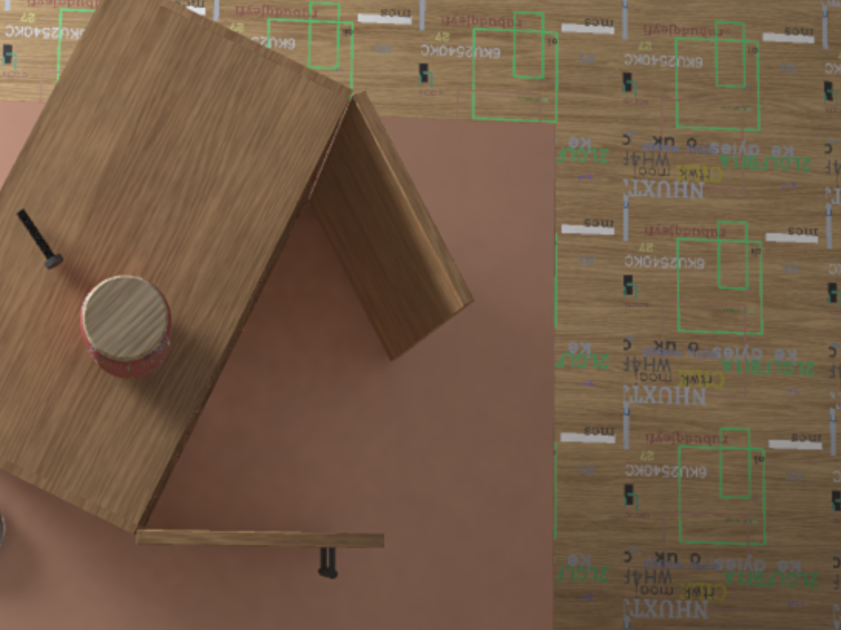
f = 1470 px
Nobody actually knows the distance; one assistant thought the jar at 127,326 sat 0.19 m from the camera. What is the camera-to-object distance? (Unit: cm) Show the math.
Real size ~ 7.8 cm
Opposite edges: (81, 326), (170, 326)
Size in pixels = 170 - 81 = 89 px
Distance = focal length * real size / size in pixels = 1470 * 7.8 / 89 = 128.8 cm
